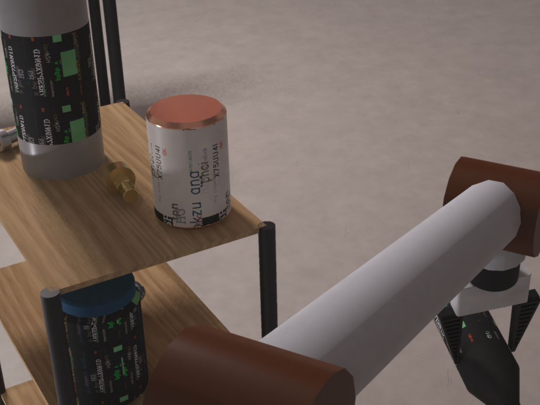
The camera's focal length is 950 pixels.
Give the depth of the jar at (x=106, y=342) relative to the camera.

Around 0.906 meters

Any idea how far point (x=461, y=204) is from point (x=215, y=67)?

Around 1.901 meters

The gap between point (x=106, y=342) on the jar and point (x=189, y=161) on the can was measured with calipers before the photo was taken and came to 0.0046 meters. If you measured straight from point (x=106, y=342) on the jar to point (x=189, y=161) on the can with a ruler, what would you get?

I think there's been a mix-up: it looks like 0.194 meters, not 0.0046 meters.

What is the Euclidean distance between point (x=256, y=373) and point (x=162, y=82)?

Around 2.195 meters

